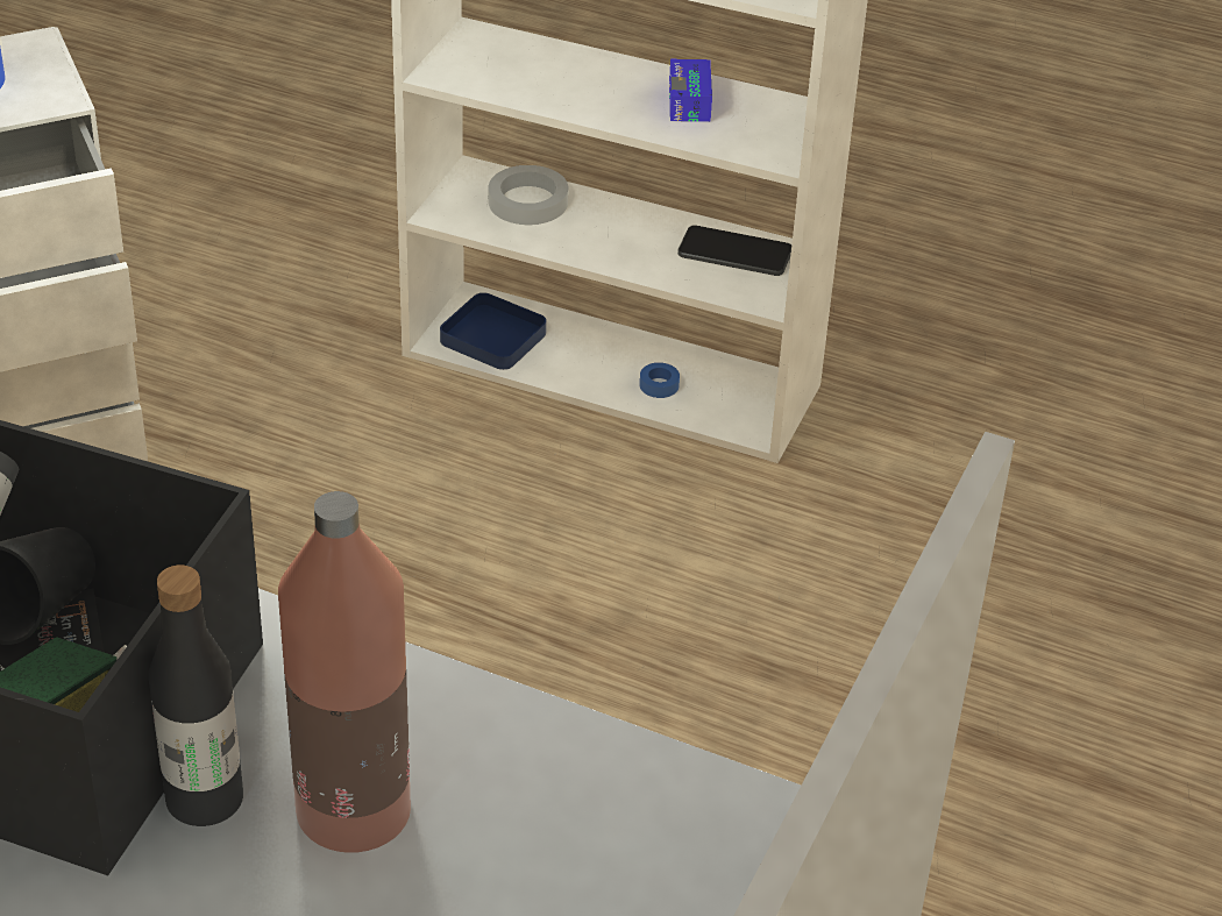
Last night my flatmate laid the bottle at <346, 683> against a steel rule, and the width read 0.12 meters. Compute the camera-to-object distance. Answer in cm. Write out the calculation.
Actual size ≈ 12.0 cm (given)
Edge pixels: (283, 674), (406, 669)
Apparent size = √((406 − 283)² + (674 − 669)²) = 123 px
Focal length ≈ 2310 px
Distance = focal length × actual size ÷ apparent size = 2310 × 12.0 ÷ 123 = 225.4 cm
